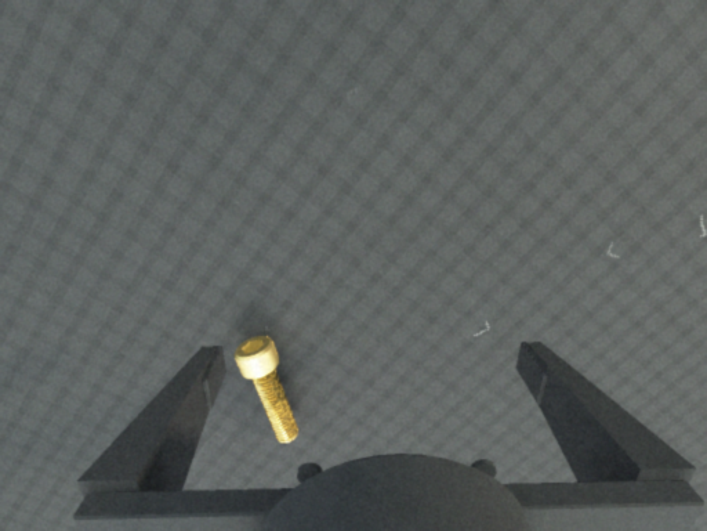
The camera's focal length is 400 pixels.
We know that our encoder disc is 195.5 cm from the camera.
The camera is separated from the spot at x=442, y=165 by 16.7 cm.
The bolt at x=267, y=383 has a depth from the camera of 19.2 cm.
